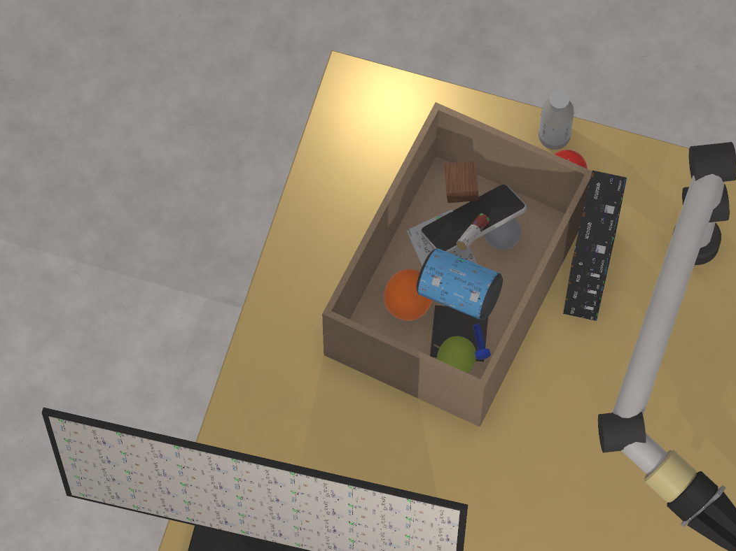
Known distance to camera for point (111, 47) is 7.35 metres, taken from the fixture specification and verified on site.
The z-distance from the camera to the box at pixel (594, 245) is 5.73 metres.
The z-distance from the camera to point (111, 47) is 7.35 metres.
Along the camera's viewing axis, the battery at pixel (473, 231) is 5.84 metres out.
